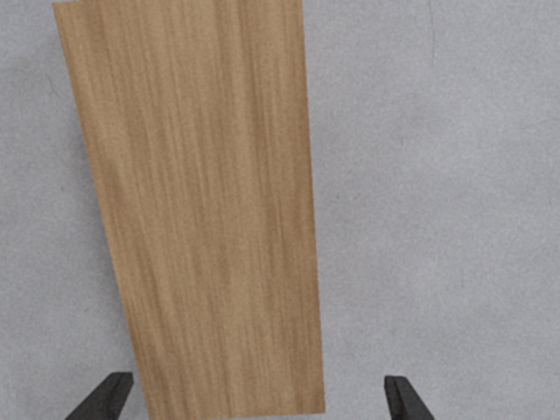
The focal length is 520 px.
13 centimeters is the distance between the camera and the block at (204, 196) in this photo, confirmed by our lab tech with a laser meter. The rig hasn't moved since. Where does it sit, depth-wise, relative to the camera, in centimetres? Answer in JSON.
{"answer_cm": 13}

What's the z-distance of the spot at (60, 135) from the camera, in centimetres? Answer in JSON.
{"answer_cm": 17.1}

